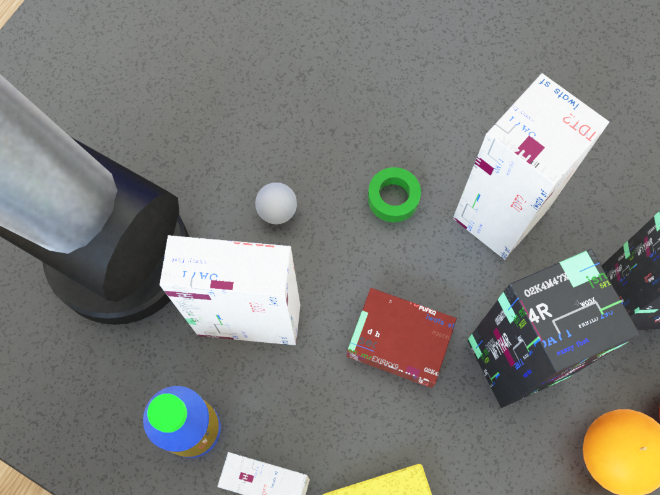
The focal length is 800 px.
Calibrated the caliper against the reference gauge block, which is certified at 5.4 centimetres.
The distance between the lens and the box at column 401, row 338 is 77.1 centimetres.
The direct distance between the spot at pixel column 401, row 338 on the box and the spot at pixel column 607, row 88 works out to 37.3 centimetres.
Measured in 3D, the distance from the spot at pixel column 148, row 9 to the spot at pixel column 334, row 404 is 50 centimetres.
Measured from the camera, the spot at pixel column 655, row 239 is 67.7 centimetres away.
